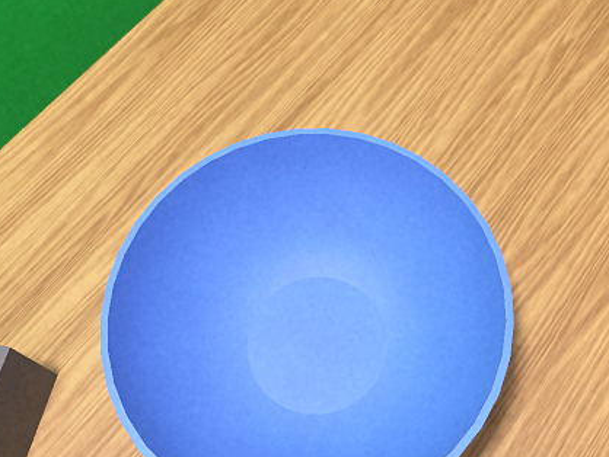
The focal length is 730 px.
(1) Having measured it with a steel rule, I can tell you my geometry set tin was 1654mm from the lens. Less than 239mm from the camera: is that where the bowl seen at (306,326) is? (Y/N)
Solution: N.
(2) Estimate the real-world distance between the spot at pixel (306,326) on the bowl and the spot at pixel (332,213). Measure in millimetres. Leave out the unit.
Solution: 56
